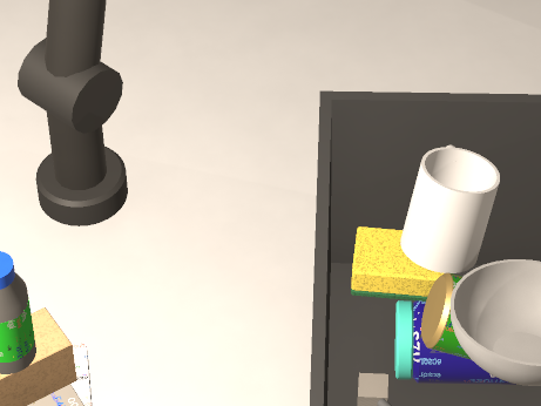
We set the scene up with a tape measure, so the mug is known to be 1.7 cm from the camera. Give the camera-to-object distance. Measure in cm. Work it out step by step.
1.7 cm can't be right, so I'll go by the picture.
Physical size ~ 10.8 cm
Opposite edges: (432, 270), (466, 150)
Apparent size = sqrt((466 - 432)**2 + (270 - 150)**2) = 125 px
Focal length ~ 1960 px
Depth = focal length * physical size / apparent size = 1960 * 10.8 / 125 = 169.3 cm
